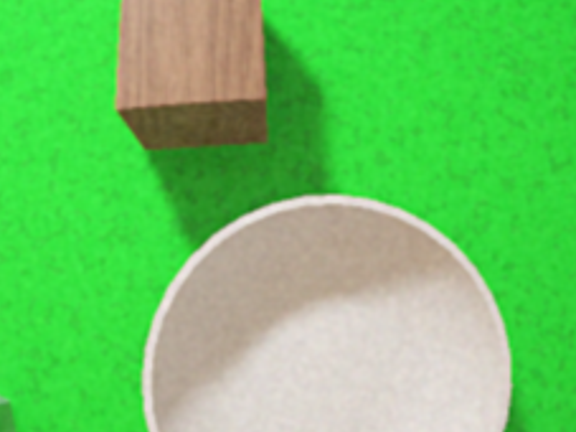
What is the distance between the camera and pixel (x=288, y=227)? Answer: 224 mm.
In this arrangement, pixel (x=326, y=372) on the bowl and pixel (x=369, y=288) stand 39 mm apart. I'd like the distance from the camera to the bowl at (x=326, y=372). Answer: 219 mm.
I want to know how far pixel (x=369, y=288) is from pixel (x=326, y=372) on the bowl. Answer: 39 mm.
